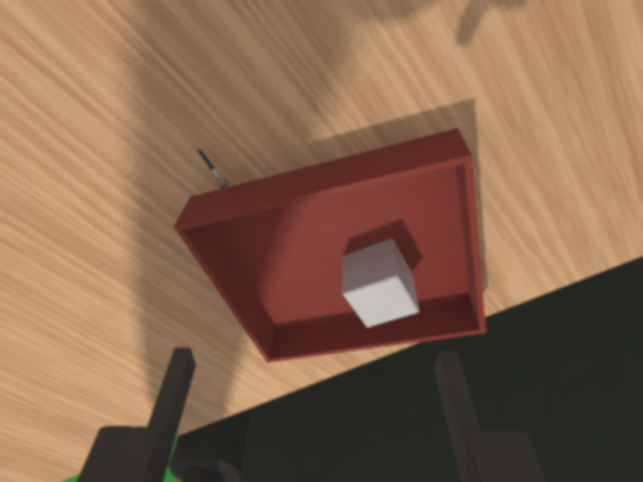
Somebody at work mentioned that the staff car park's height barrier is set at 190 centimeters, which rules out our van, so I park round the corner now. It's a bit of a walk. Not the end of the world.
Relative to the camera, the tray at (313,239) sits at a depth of 25.4 centimeters.
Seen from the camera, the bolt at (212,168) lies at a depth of 22.3 centimeters.
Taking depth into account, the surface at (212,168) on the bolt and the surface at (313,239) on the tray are 7.6 centimeters apart.
